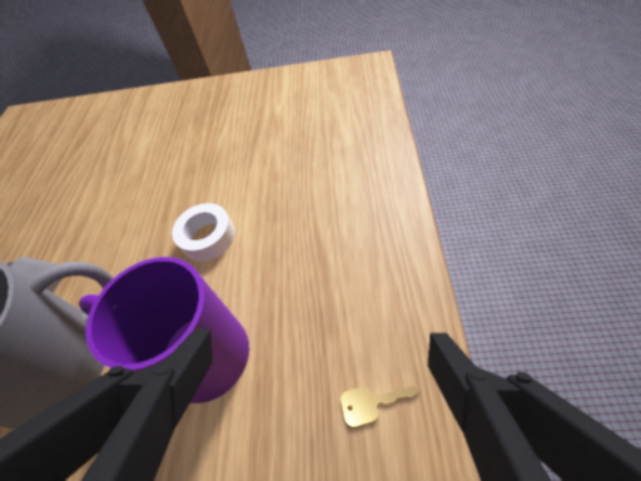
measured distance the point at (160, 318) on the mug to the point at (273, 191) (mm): 161
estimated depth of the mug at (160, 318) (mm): 269
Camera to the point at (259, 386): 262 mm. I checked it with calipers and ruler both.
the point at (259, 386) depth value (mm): 262
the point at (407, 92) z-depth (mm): 1739
